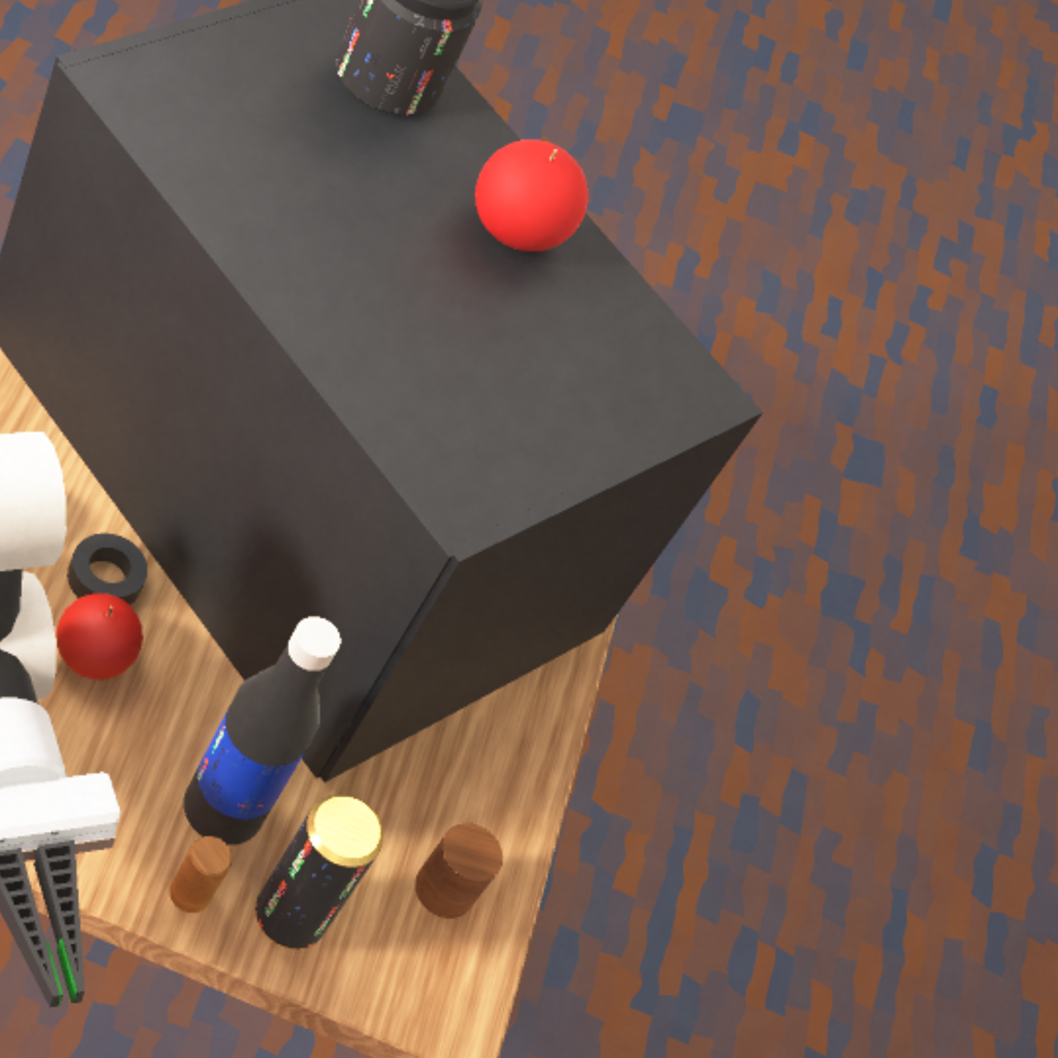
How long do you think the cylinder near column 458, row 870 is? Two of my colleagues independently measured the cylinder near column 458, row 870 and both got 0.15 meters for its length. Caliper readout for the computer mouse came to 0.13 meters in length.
0.15 meters.
